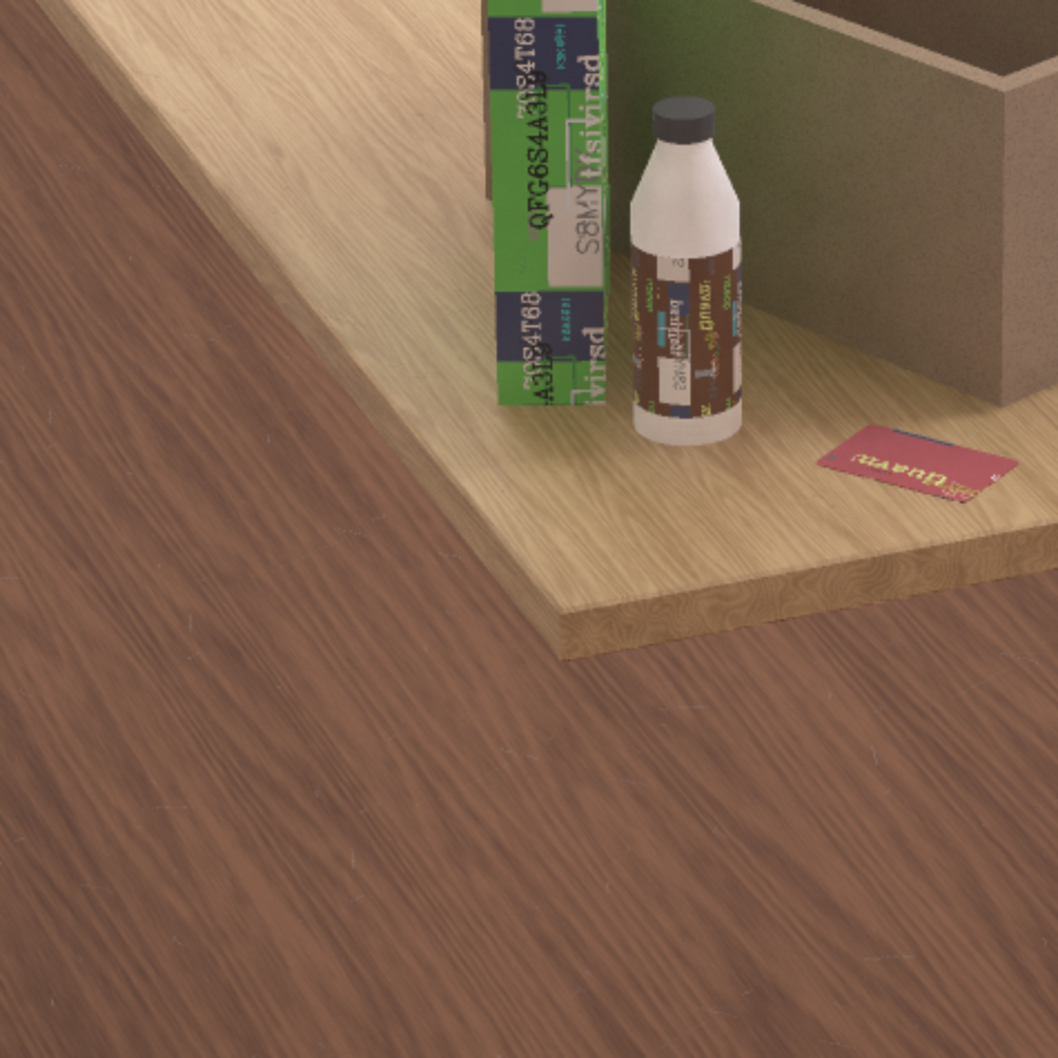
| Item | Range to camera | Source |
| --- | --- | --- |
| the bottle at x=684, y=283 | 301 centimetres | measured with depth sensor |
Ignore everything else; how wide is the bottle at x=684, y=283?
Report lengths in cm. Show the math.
Distance from the camera ≈ 301.0 cm (from the question)
Endpoints: (631, 270), (738, 270)
Size in pixels = 738 − 631 = 107 px
Focal length ≈ 6180 px
Physical size = distance from the camera × size in pixels / focal length = 301.0 × 107 / 6180 = 5.2 cm
